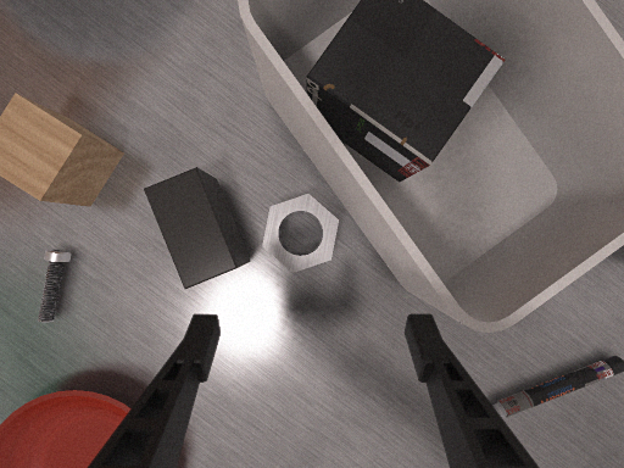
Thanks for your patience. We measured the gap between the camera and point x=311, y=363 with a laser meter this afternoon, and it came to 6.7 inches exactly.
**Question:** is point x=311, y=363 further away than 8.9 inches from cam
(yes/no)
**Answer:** no

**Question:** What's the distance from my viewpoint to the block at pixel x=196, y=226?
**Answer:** 5.4 inches

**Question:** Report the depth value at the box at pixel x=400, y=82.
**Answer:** 4.9 inches

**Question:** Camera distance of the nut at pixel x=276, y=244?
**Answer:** 6 inches

